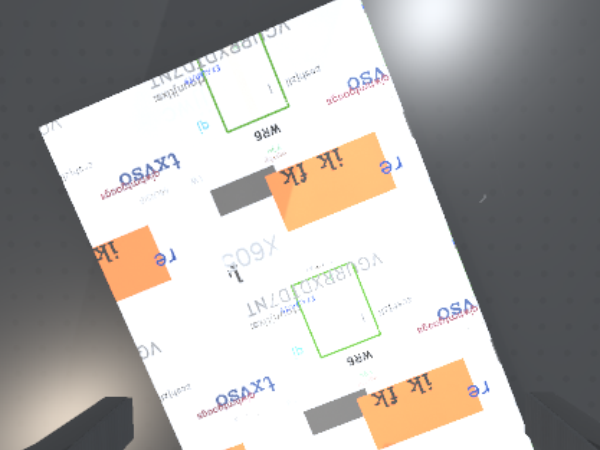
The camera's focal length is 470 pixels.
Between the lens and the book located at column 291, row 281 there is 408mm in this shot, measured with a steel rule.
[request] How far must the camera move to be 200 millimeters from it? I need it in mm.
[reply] 208 millimeters.
